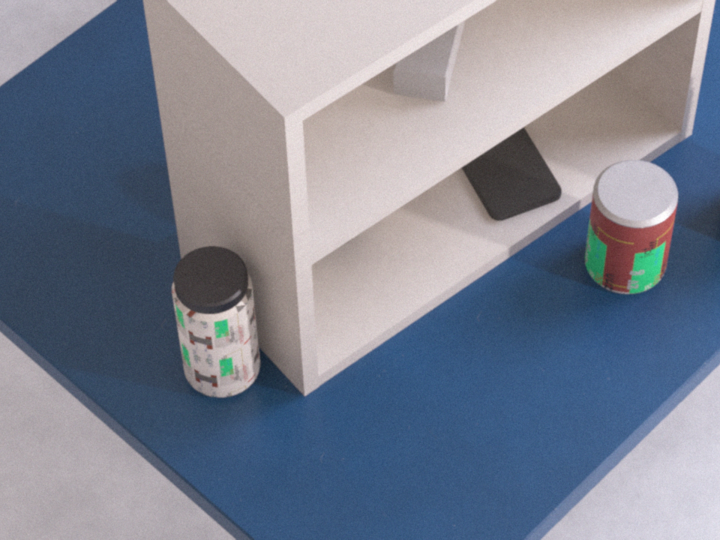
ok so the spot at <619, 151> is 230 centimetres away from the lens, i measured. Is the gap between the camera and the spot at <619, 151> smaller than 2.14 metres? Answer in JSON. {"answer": false}
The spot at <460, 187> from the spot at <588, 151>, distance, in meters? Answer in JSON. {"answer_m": 0.15}
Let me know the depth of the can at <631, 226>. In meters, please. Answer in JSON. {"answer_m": 2.11}
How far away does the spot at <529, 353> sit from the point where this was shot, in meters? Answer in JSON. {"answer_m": 2.17}
